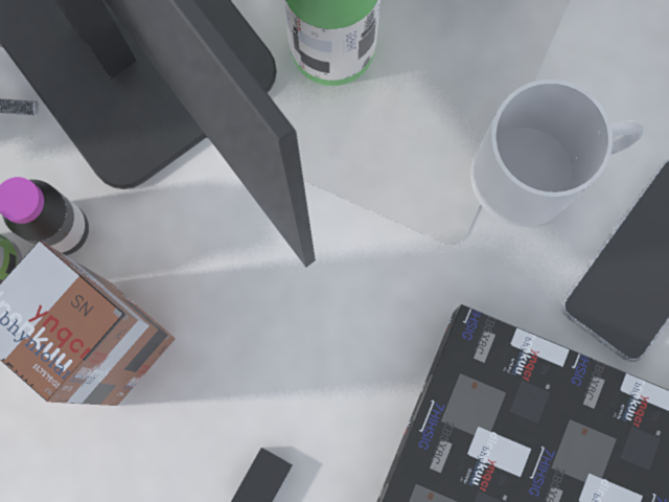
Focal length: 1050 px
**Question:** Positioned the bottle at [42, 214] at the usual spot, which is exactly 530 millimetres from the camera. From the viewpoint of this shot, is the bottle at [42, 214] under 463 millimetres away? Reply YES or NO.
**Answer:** NO

